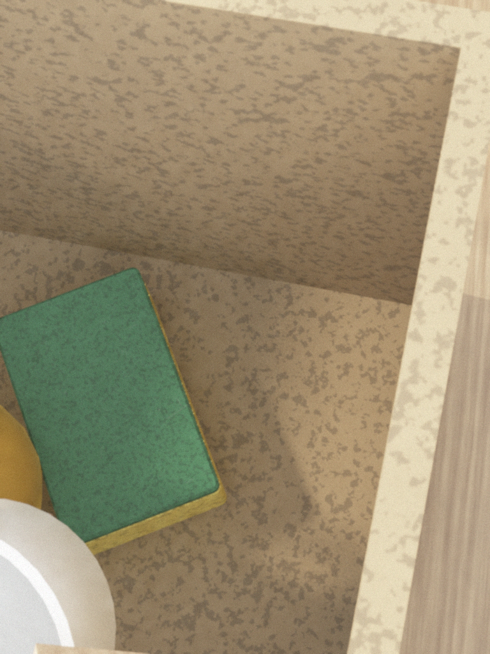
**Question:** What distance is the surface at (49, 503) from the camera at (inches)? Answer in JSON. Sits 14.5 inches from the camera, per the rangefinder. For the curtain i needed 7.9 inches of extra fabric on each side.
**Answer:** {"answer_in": 14.5}

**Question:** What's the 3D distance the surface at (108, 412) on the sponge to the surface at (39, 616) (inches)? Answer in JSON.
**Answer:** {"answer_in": 2.5}

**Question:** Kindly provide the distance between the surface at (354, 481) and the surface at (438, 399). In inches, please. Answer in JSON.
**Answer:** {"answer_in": 6.2}

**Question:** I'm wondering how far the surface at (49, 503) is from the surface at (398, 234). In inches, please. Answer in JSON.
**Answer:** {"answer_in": 5}

